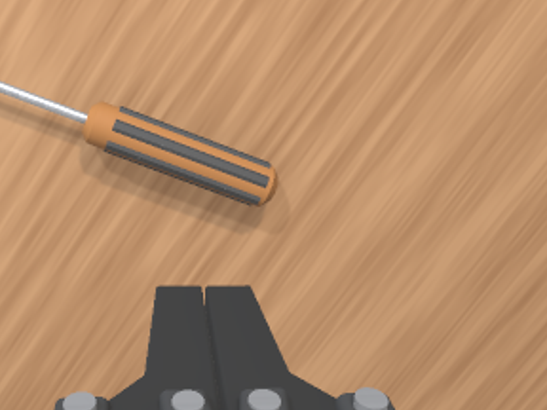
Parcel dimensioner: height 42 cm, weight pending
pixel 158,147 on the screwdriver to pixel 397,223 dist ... 11 cm
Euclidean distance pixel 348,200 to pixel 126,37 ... 11 cm
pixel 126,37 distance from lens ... 22 cm
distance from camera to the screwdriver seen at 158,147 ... 22 cm
